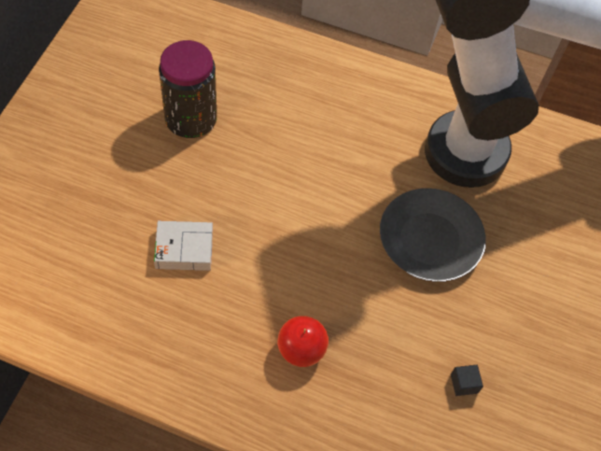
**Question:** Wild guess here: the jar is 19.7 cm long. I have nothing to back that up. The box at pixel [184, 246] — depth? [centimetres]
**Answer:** Around 127.3 cm

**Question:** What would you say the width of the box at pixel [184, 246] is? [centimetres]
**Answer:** Around 8.1 cm

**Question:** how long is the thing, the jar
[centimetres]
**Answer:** Around 15.7 cm

